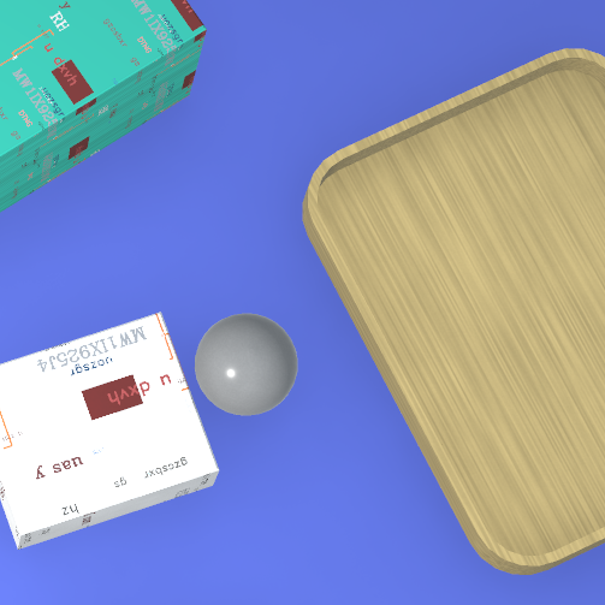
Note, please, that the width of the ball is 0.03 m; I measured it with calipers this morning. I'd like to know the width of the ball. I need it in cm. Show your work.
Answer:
True size ≈ 3.0 cm (your figure)
There's nothing to calculate: the width is 3.0 cm.
